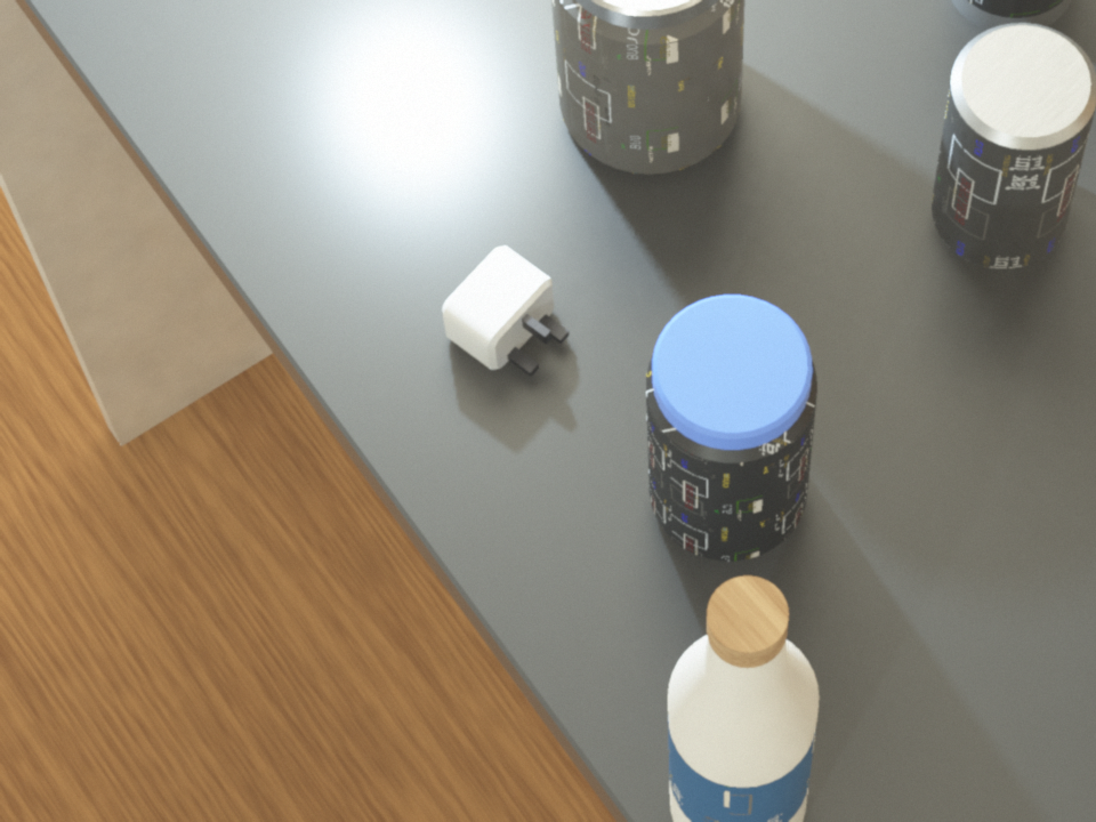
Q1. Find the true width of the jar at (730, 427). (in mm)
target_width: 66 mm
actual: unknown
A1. 70 mm

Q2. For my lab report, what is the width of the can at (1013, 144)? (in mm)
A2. 64 mm

